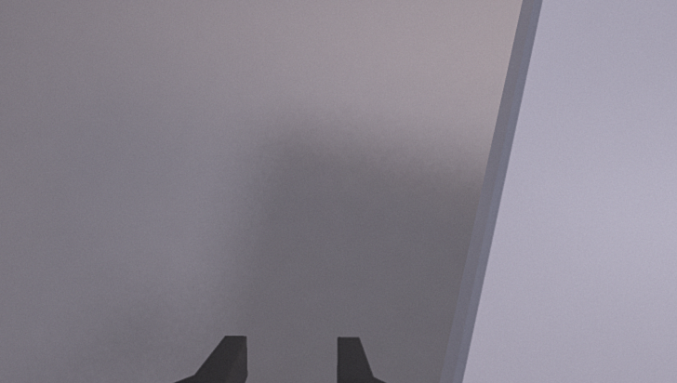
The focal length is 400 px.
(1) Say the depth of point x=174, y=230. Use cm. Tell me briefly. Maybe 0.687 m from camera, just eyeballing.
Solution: Estimated at 82.9 centimeters.
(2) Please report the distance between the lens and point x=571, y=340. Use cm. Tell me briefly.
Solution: 9.7 centimeters or so.
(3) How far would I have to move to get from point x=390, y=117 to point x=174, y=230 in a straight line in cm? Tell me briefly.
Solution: Roughly 50.3 centimeters.
